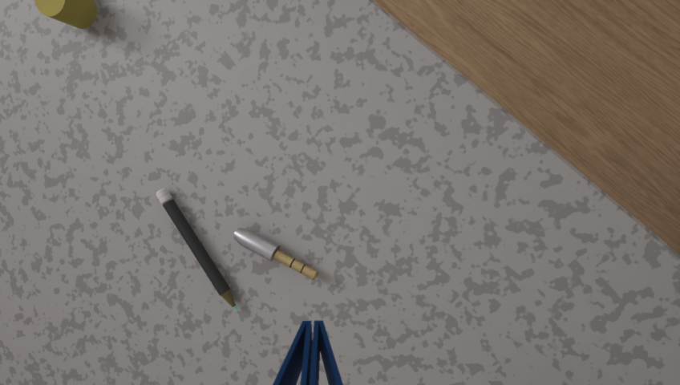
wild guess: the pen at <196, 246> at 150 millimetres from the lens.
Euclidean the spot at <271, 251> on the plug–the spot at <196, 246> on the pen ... 55 millimetres.
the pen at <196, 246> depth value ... 268 millimetres.
